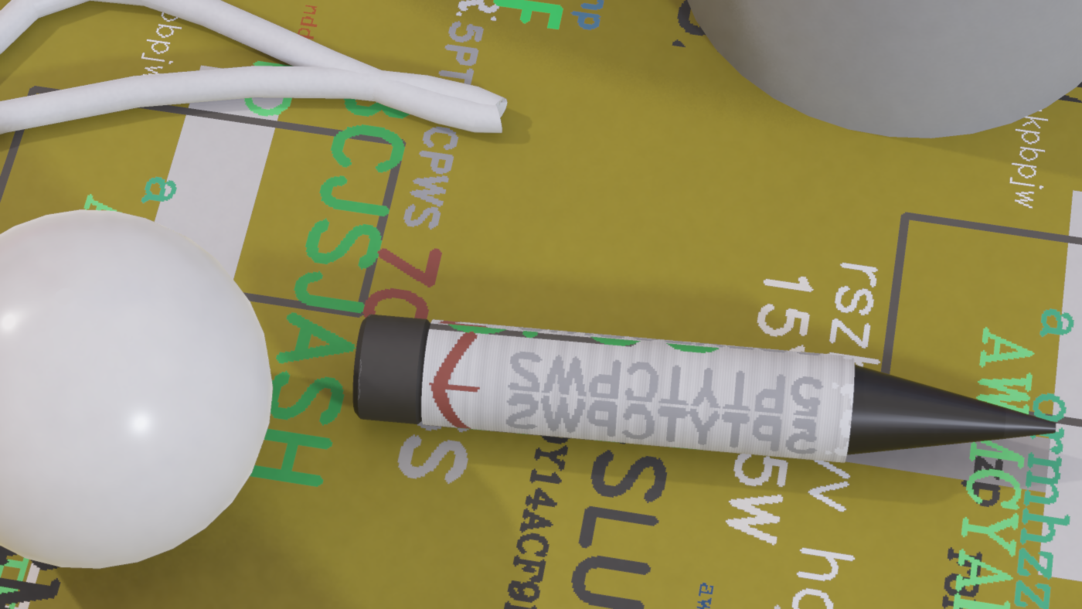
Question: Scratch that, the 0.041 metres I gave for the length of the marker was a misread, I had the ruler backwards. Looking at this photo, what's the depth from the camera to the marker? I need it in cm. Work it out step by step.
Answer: Physical size ≈ 11.6 cm
Edge pixels: (354, 365), (1056, 428)
Size in pixels = √((1056 - 354)² + (428 - 365)²) = 705 px
Focal length ≈ 2700 px
Depth = focal length × physical size / size in pixels = 2700 × 11.6 / 705 = 44.4 cm
